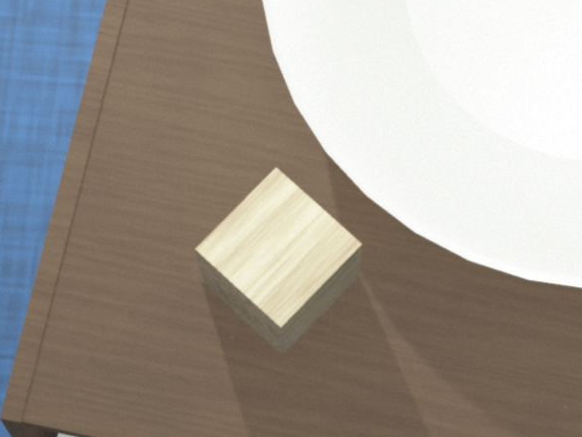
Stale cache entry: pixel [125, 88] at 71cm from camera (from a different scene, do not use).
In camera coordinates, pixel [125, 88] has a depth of 63.4cm.
